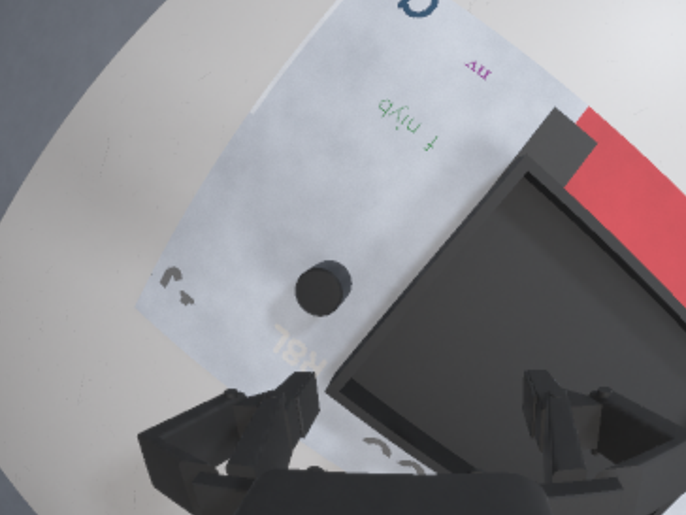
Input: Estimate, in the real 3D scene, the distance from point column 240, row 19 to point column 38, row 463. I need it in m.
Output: 0.367 meters
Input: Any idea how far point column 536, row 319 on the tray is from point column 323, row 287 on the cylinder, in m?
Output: 0.11 meters
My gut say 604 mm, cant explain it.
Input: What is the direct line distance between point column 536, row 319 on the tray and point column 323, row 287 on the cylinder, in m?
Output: 0.11 meters
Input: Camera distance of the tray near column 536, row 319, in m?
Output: 0.228 meters
